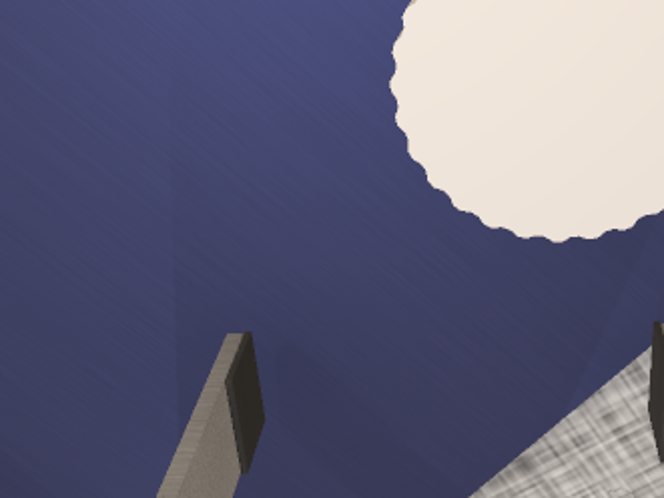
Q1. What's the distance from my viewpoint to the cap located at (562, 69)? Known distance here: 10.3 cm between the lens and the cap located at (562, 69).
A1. 10.3 cm

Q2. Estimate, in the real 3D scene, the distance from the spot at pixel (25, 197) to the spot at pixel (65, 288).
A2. About 1.6 cm

